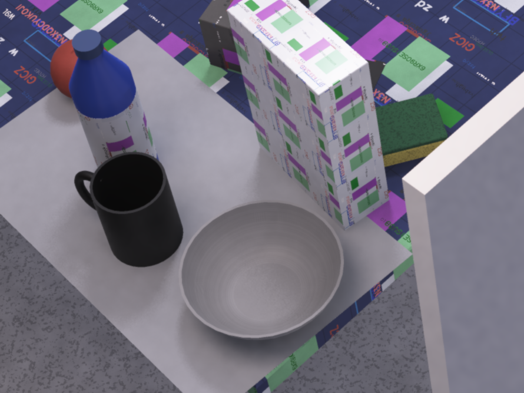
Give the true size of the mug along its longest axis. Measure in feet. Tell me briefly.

It's about 0.4 feet long.

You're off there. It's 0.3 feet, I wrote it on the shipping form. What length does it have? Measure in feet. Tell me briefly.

From what you told me, 0.3 feet.

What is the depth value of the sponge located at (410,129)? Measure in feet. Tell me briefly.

4.5 feet.

